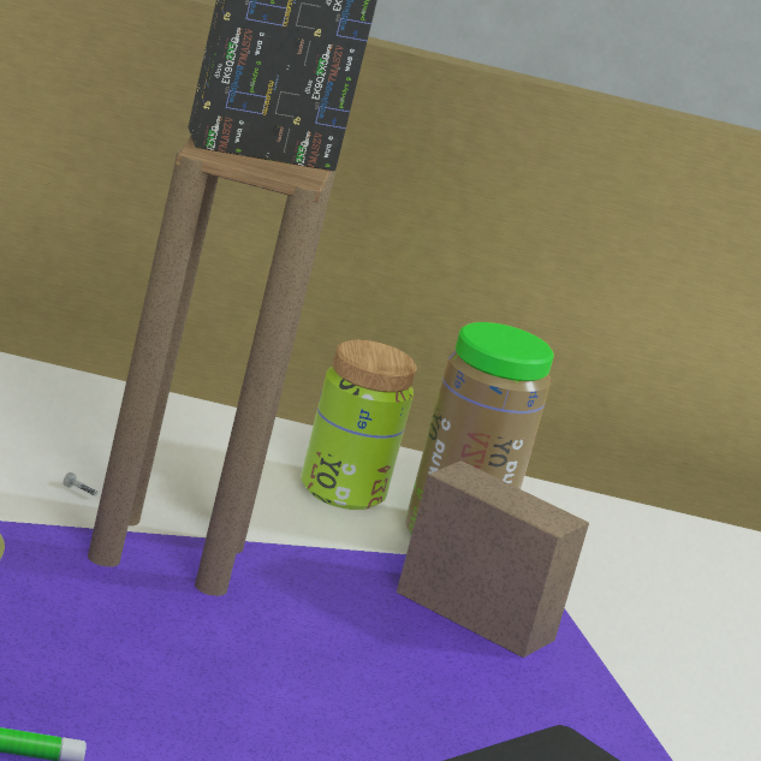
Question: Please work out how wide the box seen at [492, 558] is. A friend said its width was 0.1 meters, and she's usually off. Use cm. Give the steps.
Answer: Depth ≈ 171.2 cm
Endpoints: (414, 522), (568, 596)
Size in pixels = √((568 − 414)² + (596 − 522)²) = 171 px
Focal length ≈ 2740 px
Actual size = depth × size in pixels ÷ focal length = 171.2 × 171 ÷ 2740 = 10.7 cm
